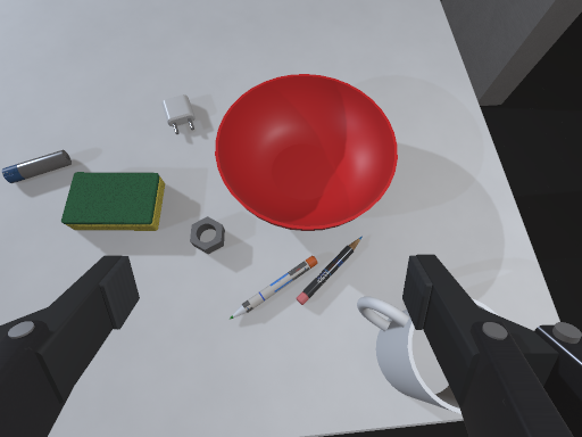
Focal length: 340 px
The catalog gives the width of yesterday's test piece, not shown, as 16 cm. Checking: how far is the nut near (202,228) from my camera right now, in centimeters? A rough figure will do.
36
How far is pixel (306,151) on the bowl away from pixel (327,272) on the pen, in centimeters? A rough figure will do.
15
